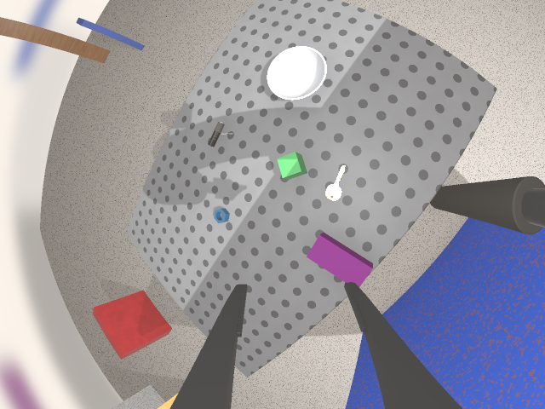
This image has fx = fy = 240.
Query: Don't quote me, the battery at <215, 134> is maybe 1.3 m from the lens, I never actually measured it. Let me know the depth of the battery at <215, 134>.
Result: 0.437 m
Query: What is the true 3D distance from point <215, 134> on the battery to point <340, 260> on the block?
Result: 0.319 m
